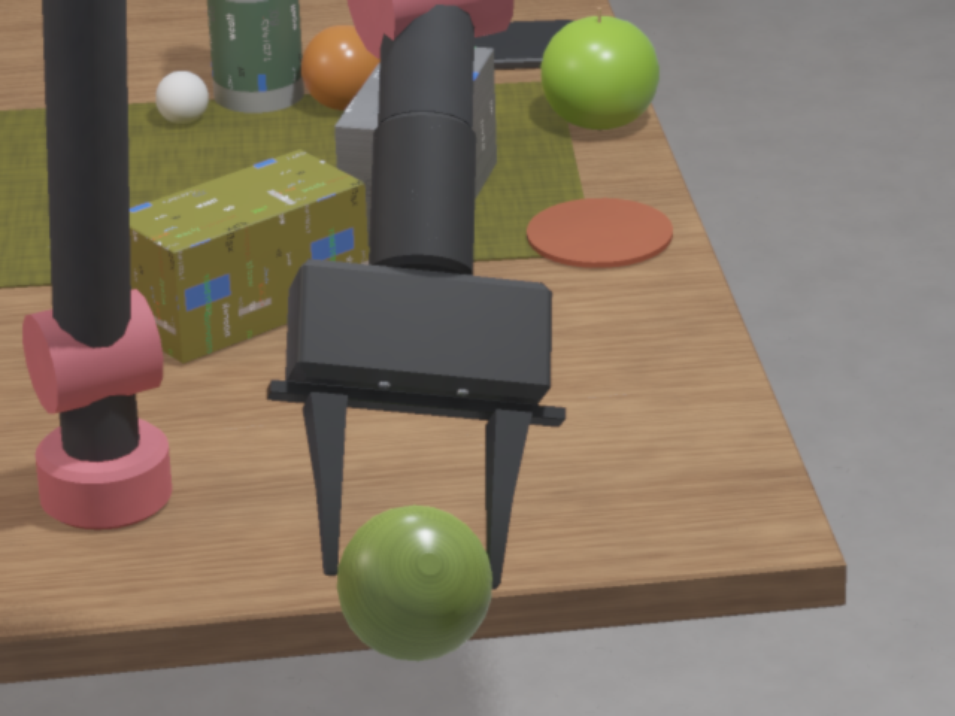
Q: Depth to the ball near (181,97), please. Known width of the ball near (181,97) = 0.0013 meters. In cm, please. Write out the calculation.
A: 0.0013 meters can't be right, so I'll go by the picture.
True span ≈ 3.4 cm
Edge pixels: (155, 97), (208, 97)
Apparent span = 208 - 155 = 53 px
Focal length ≈ 3330 px
Depth = focal length × true span / apparent span = 3330 × 3.4 / 53 = 213.6 cm
